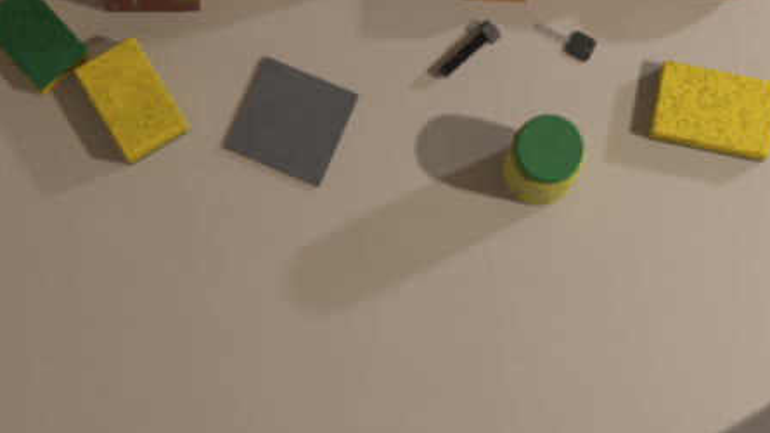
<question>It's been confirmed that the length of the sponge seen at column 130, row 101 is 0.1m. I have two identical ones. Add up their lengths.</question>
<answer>0.2m</answer>
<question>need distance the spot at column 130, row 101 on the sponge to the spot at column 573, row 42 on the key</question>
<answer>approximately 0.41m</answer>
